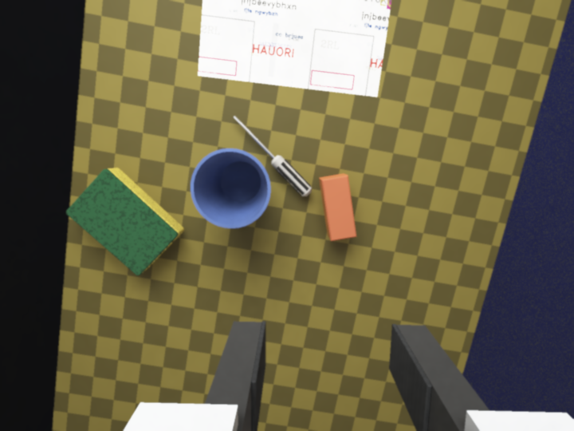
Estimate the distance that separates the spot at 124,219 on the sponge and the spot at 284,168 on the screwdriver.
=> A straight line from the spot at 124,219 on the sponge to the spot at 284,168 on the screwdriver would be 192 millimetres long.
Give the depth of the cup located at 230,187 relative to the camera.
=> The distance from the camera to the cup located at 230,187 is 439 millimetres.
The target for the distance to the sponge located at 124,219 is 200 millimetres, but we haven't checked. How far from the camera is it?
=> The sponge located at 124,219 is at a depth of 415 millimetres.
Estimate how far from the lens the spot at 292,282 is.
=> The camera sees the spot at 292,282 at a depth of 465 millimetres.
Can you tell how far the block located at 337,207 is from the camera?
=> The distance from the camera to the block located at 337,207 is 415 millimetres.
